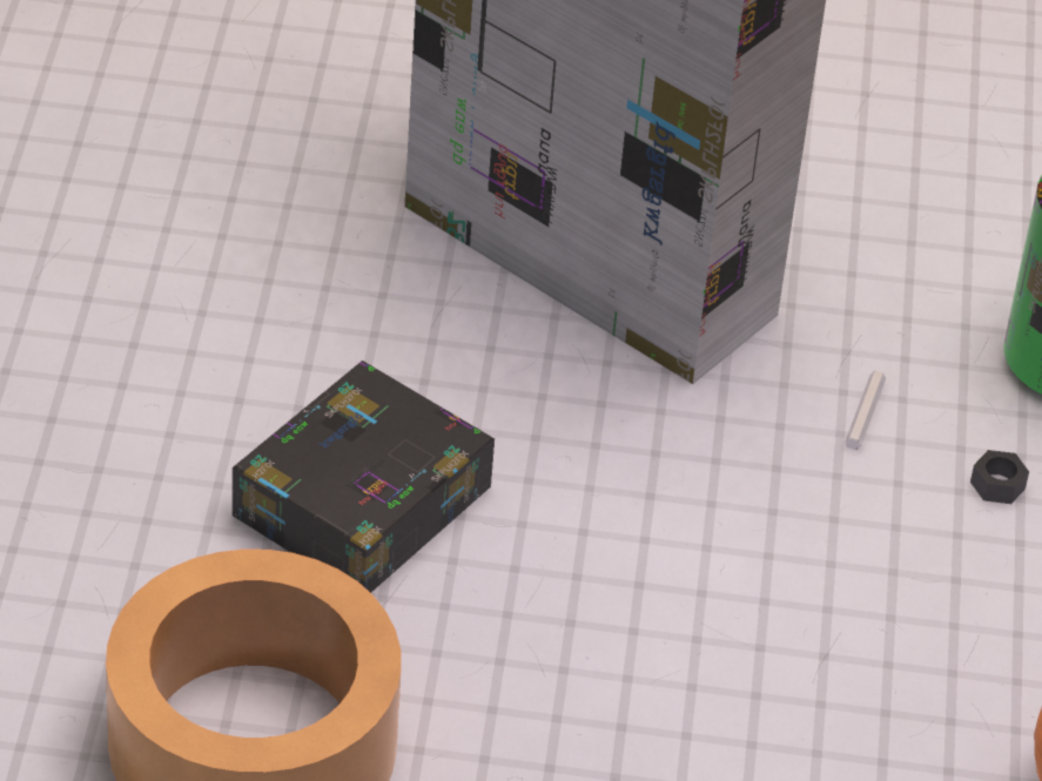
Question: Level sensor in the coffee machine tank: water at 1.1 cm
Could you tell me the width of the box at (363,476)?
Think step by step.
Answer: Distance from the camera ~ 140.8 cm
Edges: (282, 547), (440, 407)
Size in pixels = sqrt((440 - 282)**2 + (547 - 407)**2) = 211 px
Focal length ~ 3580 px
Real size = distance from the camera * size in pixels / focal length = 140.8 * 211 / 3580 = 8.3 cm
